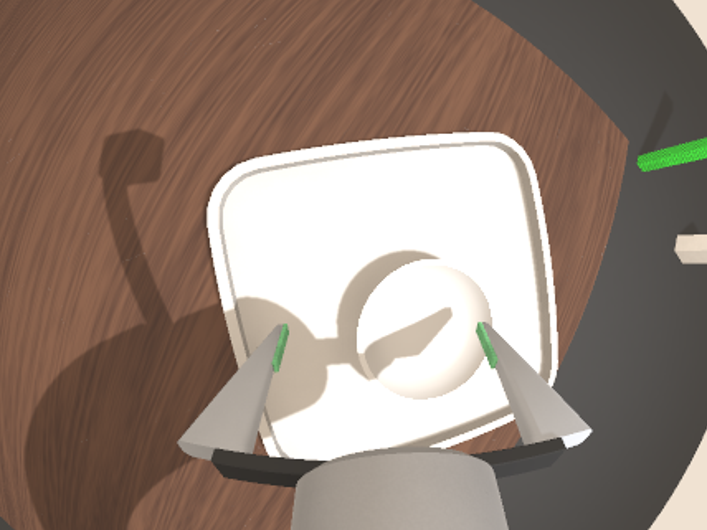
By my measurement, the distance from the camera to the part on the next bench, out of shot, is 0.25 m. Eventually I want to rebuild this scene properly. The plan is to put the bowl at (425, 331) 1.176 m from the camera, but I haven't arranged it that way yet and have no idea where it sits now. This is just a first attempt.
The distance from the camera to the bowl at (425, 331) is 0.173 m.
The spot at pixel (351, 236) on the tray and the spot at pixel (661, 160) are 1.74 m apart.
